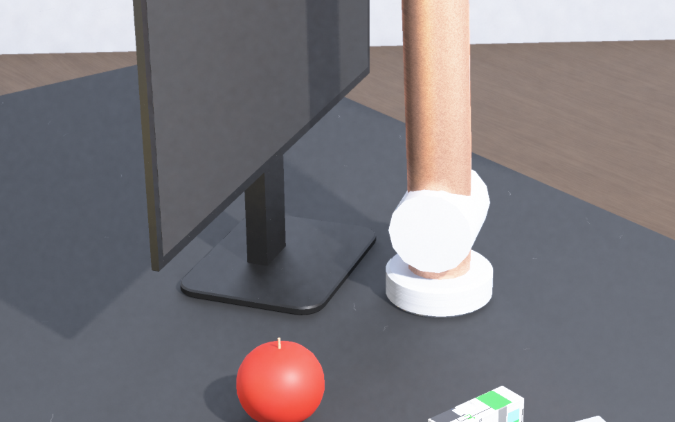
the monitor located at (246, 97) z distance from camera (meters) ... 1.48
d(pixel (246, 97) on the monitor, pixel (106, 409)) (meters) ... 0.35
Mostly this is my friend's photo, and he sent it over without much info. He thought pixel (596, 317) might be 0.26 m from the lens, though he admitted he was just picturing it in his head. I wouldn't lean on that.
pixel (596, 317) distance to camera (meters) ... 1.53
